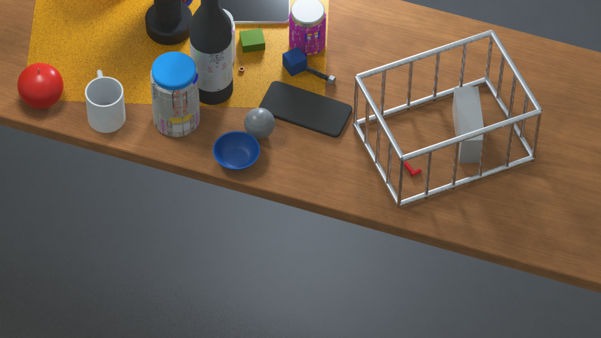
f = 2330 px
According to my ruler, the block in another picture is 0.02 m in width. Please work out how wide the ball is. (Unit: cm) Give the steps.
Distance ≈ 421.3 cm
Edges: (246, 114), (272, 131)
Apparent size = √((272 - 246)² + (131 - 114)²) = 31 px
True size = distance × apparent size / focal length = 421.3 × 31 / 2330 = 5.6 cm
